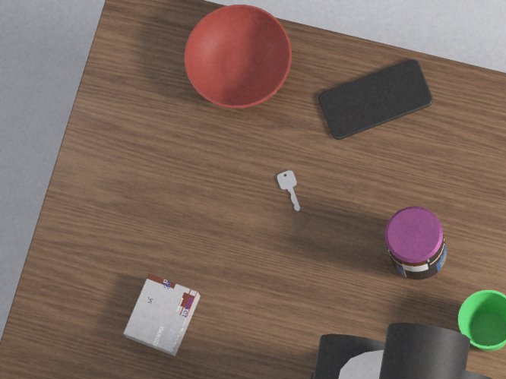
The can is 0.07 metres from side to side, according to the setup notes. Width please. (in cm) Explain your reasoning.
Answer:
Actual size = 7.0 cm (as stated)
No estimate is needed, so the answer is 7.0 cm.
